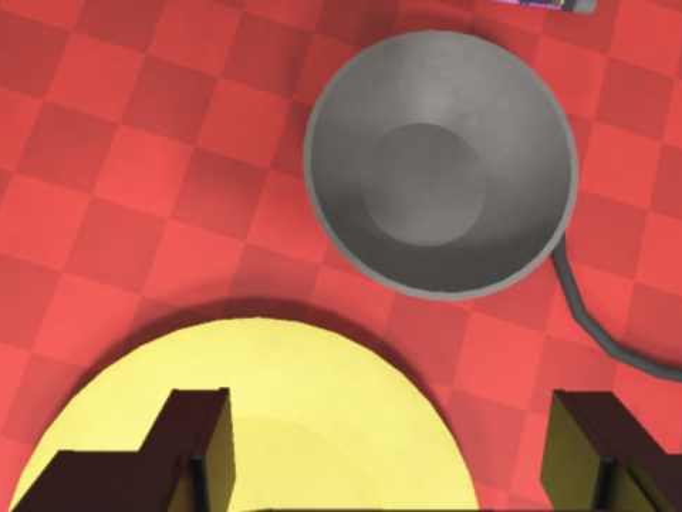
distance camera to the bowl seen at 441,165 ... 243mm
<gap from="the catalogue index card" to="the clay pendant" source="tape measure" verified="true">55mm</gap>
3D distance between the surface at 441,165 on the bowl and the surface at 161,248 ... 133mm
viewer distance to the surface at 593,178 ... 252mm
